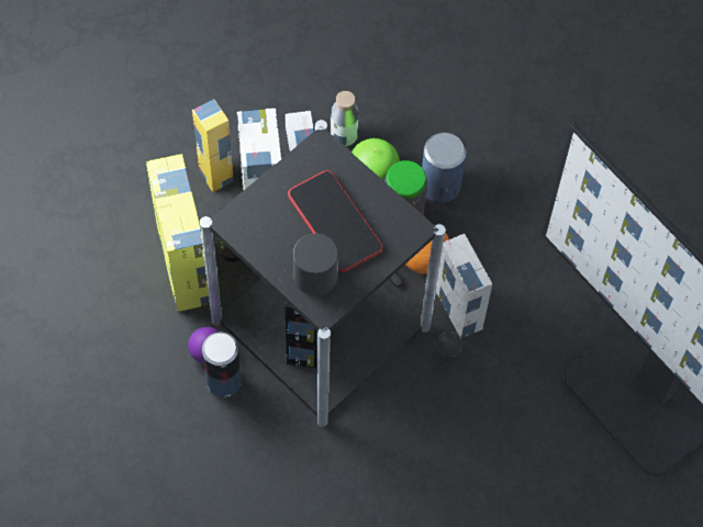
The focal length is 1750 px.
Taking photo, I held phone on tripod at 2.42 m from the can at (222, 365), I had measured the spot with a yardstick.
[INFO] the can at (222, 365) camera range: 2.42 m
